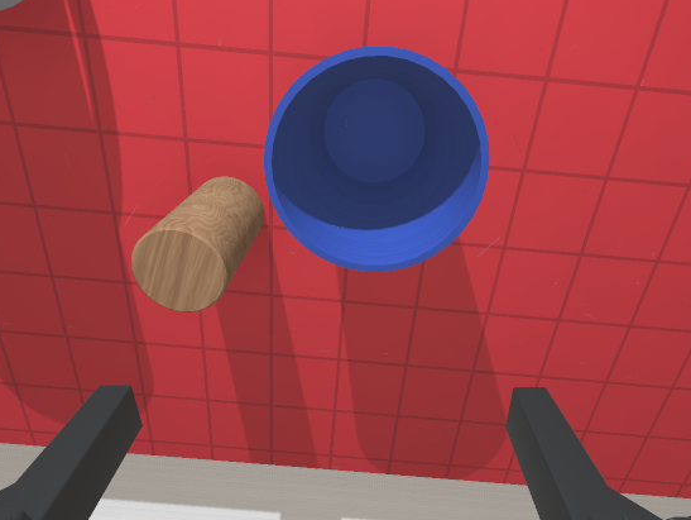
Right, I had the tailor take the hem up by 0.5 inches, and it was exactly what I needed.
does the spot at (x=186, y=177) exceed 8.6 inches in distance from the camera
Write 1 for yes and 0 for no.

1

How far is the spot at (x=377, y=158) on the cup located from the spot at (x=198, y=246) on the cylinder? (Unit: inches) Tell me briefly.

About 4.3 inches, straight-line.

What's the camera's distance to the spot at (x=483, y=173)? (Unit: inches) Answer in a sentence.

It's 6.8 inches away.

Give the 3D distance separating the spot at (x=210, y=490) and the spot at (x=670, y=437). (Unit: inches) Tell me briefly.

16.7 inches or so.

